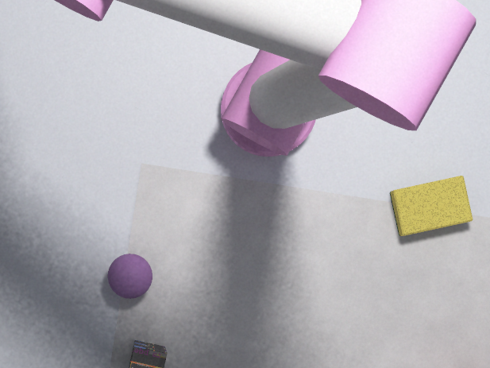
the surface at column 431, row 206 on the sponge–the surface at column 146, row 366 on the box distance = 0.43 metres
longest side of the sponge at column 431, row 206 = 0.09 metres
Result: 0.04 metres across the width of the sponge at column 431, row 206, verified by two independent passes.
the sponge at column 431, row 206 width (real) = 0.04 metres
